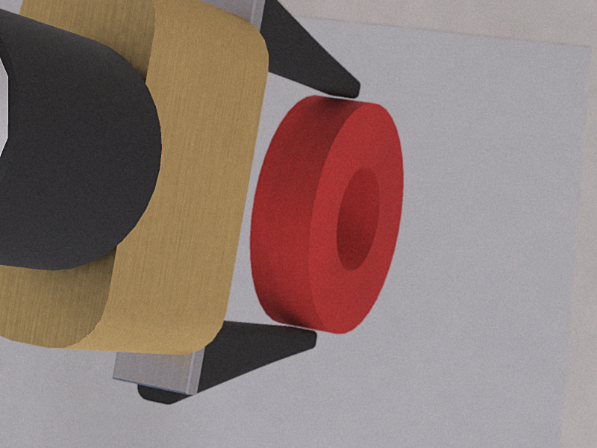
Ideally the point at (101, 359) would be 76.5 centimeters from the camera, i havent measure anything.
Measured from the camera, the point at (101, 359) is 94.8 centimeters away.
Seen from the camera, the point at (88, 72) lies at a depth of 44.4 centimeters.
